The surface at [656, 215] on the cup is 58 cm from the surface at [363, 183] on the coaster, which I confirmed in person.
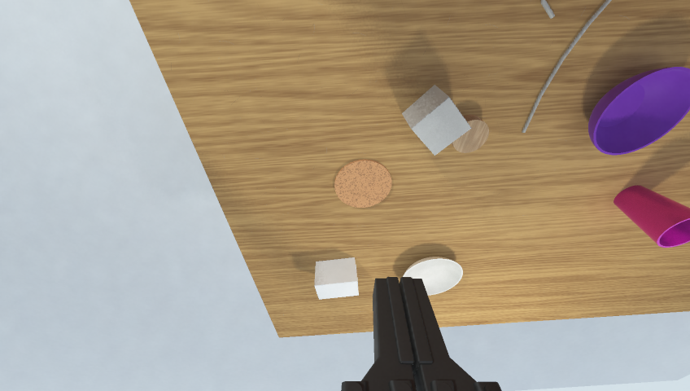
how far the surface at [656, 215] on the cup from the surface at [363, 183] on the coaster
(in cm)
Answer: I get 58 cm.
